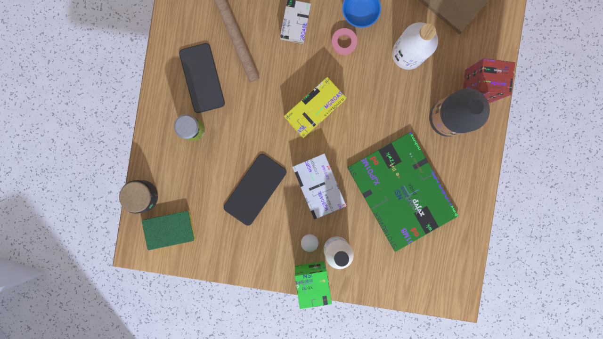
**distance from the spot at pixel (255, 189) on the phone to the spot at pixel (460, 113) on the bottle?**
52 centimetres

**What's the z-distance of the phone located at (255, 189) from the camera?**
197 centimetres

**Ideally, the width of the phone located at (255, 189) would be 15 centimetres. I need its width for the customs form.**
8 centimetres

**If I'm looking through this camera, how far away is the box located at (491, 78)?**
179 centimetres

